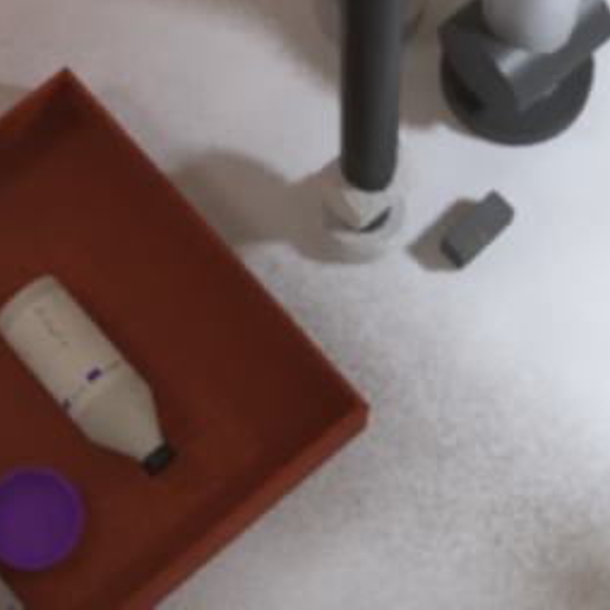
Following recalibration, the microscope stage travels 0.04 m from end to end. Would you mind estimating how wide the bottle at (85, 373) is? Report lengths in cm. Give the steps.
Distance: about 210.9 cm
Edge pixels: (64, 404), (120, 356)
Size in pixels = sqrt((120 - 64)^2 + (404 - 356)^2) = 74 px
Focal length: about 2520 px
Real size = distance * size in pixels / focal length = 210.9 * 74 / 2520 = 6.2 cm
